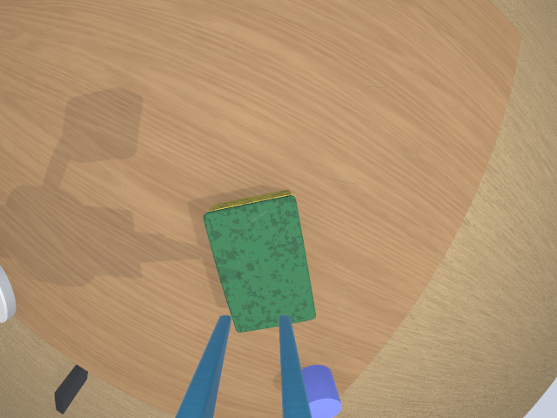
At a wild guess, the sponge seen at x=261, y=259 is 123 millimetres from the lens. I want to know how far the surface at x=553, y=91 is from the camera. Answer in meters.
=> about 0.983 m
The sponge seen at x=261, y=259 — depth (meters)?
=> about 0.166 m
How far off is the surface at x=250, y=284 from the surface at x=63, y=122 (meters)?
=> about 0.208 m
